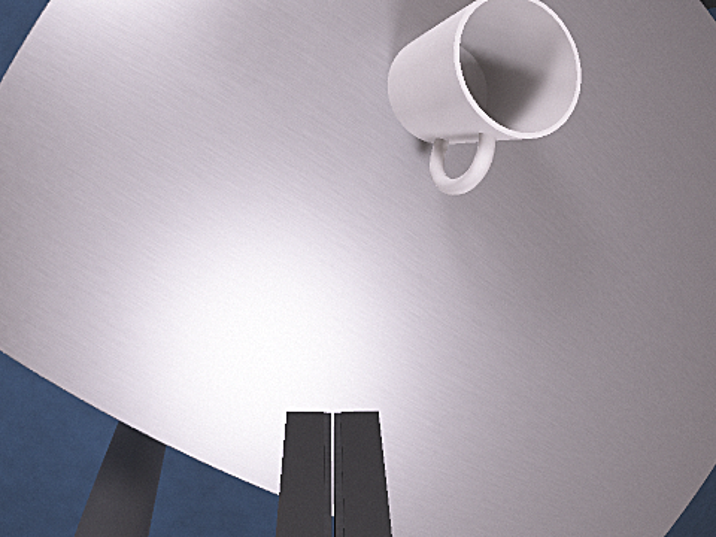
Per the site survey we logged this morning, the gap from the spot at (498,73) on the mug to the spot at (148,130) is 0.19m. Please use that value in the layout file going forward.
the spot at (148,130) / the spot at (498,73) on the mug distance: 0.19m
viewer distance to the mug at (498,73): 0.25m
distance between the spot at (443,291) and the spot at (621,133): 0.17m
